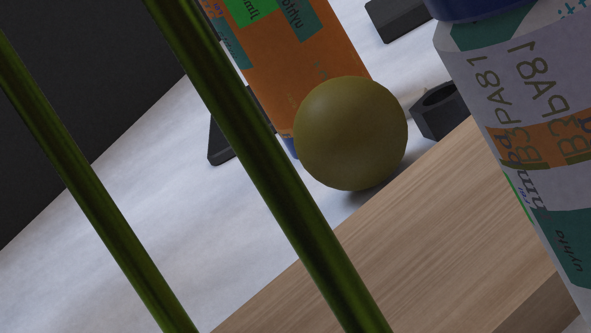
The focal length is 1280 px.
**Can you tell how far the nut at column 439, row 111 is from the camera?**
about 63.6 cm

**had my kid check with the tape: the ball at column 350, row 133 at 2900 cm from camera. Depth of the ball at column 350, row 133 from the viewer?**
I think there's been a mix-up: it looks like 60.3 cm, not 2900 cm.

